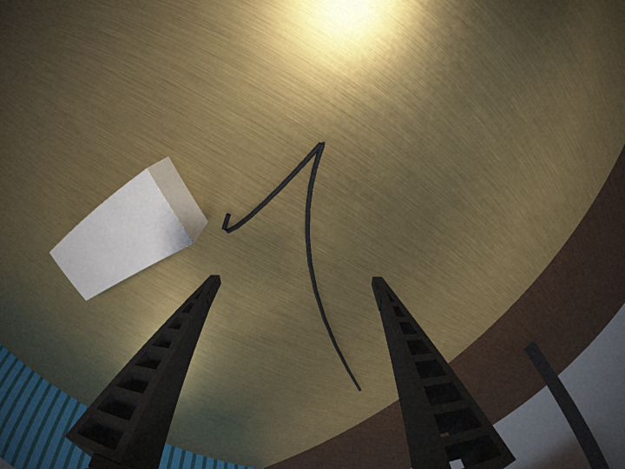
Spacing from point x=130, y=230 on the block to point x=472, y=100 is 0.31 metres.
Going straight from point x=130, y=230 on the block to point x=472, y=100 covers 0.31 metres.
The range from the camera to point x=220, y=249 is 0.252 metres.
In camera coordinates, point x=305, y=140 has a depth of 0.21 metres.
